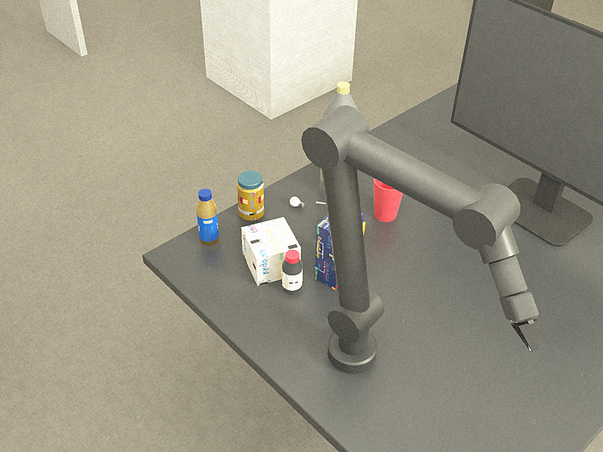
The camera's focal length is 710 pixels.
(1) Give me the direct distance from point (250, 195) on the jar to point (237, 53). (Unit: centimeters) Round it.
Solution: 171
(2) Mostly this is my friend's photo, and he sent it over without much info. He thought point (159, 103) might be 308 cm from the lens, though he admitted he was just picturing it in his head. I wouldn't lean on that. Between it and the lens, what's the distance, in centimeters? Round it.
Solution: 336
